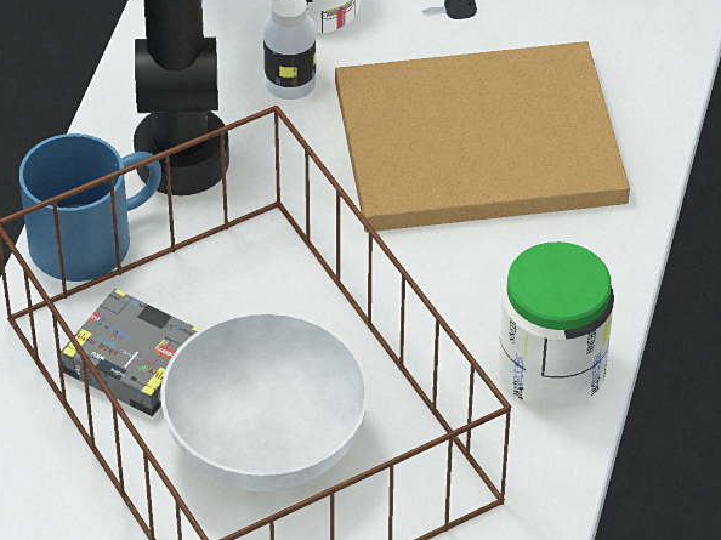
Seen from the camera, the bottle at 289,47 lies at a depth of 2.4 meters.
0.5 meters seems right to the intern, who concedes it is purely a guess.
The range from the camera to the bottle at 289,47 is 2.4 meters.
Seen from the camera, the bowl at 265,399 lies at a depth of 2.2 meters.
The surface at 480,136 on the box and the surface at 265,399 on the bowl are 0.3 meters apart.
